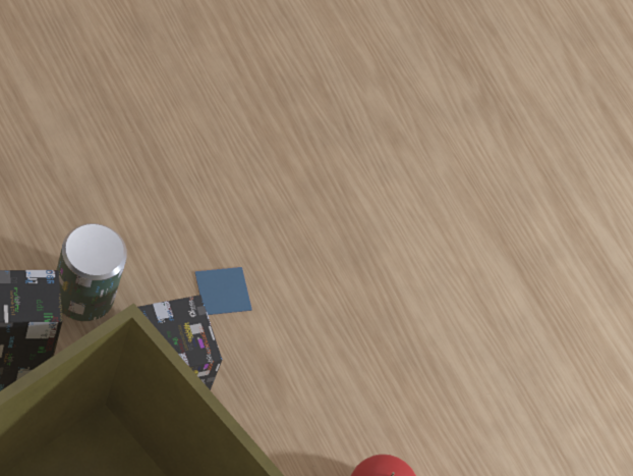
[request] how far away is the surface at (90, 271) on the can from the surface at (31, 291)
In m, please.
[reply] 0.15
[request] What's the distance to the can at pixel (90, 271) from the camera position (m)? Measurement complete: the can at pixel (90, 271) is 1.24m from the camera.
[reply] 1.24
